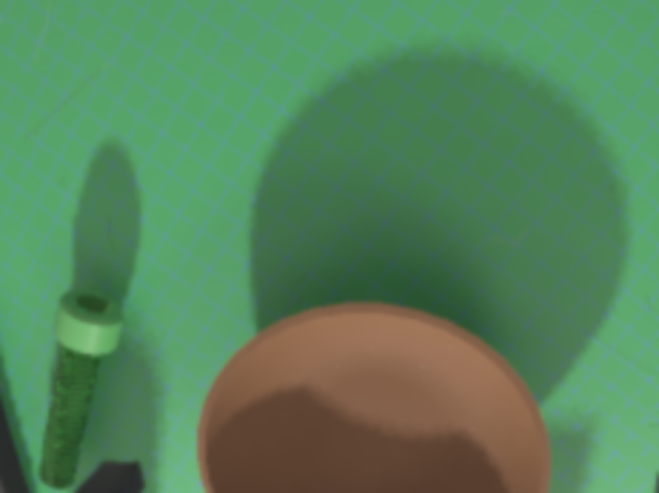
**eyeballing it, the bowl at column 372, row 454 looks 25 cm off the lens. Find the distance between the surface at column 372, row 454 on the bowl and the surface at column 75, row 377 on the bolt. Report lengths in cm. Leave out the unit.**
11.2

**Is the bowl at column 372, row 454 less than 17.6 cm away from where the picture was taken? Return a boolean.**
False

